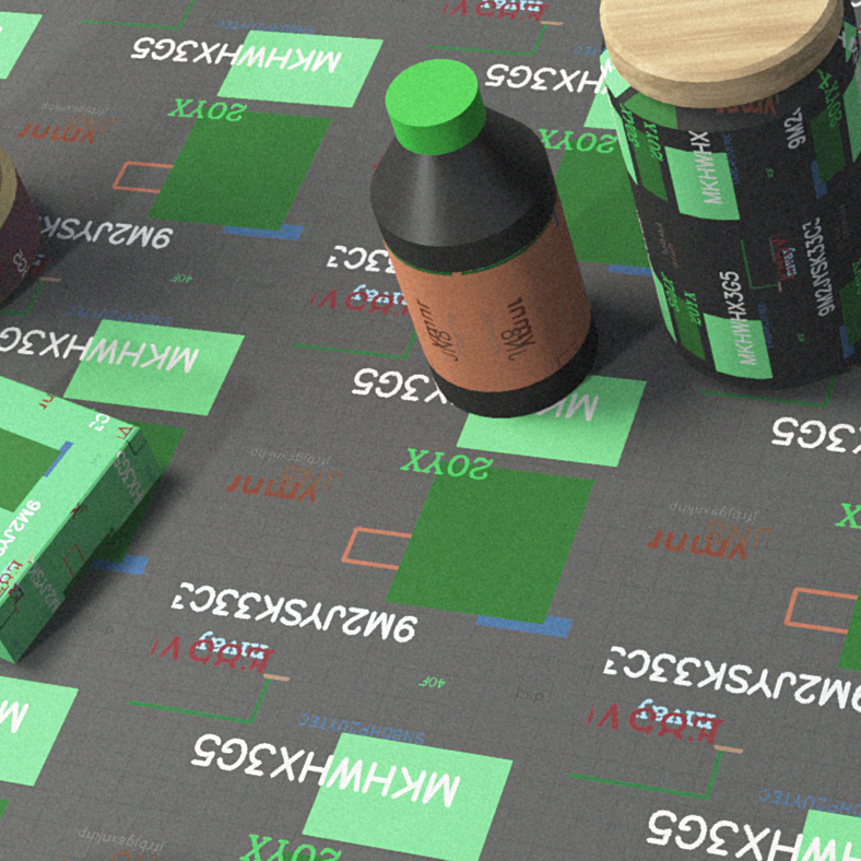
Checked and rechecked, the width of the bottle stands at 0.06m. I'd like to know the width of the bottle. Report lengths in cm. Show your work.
Physical size = 6.0 cm, as given
There's nothing to calculate: the width is 6.0 cm.
